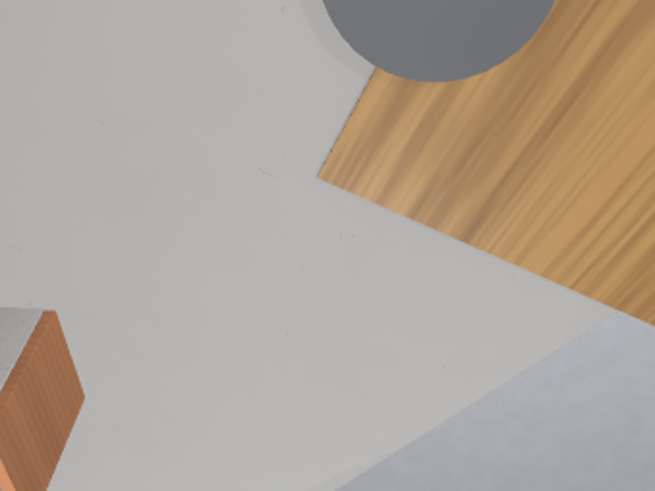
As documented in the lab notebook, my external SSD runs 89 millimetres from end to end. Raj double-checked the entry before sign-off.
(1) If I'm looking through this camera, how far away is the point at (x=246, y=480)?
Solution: About 463 millimetres
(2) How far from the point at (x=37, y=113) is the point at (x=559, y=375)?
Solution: About 1532 millimetres
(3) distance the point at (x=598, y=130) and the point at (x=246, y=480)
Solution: About 302 millimetres
